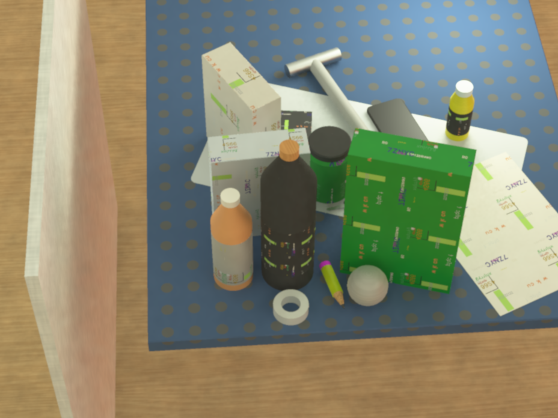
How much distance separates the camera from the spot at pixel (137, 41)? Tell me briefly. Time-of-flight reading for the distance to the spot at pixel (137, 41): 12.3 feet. 12.3 feet, going by the figure you gave.
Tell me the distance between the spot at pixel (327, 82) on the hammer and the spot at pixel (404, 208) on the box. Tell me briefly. Straight line: 1.6 feet.
